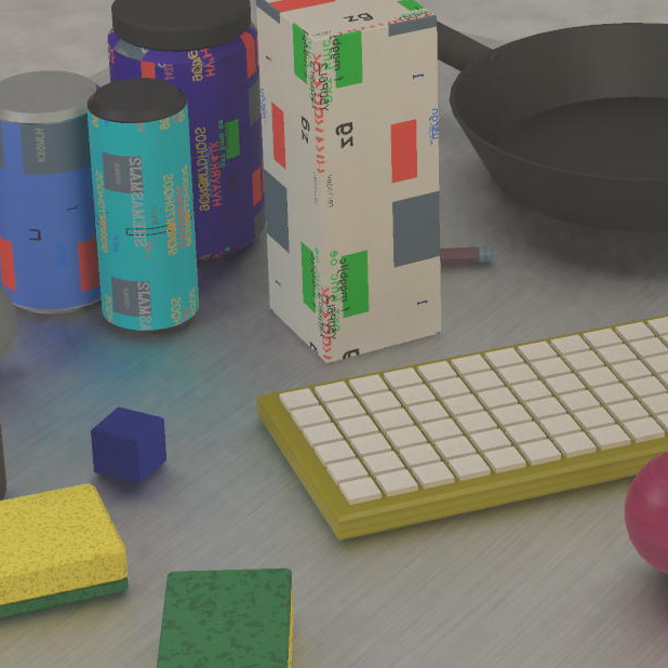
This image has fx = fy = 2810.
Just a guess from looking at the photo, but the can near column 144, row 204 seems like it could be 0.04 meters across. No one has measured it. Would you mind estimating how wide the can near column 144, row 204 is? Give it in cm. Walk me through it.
Distance from the camera ≈ 151.2 cm
Edges: (94, 209), (193, 202)
Size in the image = sqrt((193 - 94)^2 + (209 - 202)^2) = 99 px
Real size = distance from the camera * size in the image / focal length = 151.2 * 99 / 2810 = 5.3 cm
